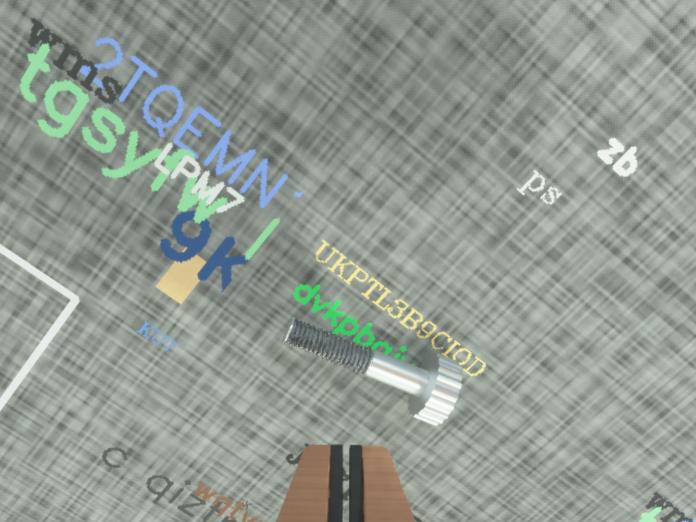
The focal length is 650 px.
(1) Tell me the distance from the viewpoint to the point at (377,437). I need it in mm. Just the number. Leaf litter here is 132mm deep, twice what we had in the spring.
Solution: 151
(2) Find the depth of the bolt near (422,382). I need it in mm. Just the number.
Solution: 134
